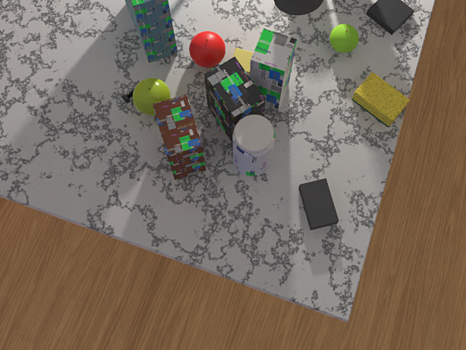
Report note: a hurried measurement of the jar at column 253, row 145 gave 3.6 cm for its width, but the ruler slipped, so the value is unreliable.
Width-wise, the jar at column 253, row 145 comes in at 7.1 cm.
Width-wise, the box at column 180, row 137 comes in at 6.1 cm.
